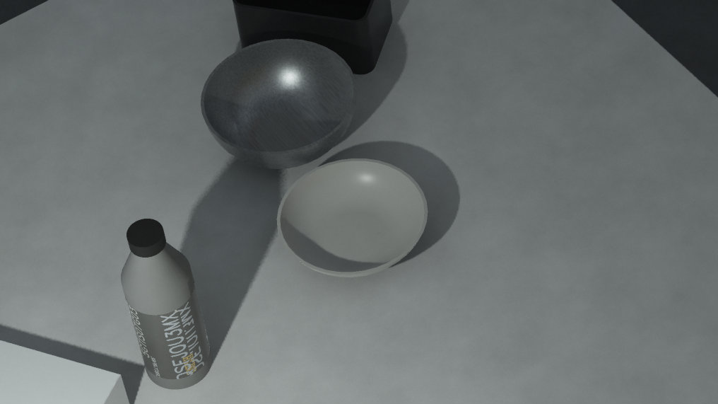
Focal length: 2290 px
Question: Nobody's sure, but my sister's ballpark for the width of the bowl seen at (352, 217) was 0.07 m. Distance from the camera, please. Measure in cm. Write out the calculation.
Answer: True size ≈ 13.3 cm
Endpoints: (277, 217), (426, 217)
Size in pixels = 426 - 277 = 149 px
Depth = focal length × true size / size in pixels = 2290 × 13.3 / 149 = 204.4 cm
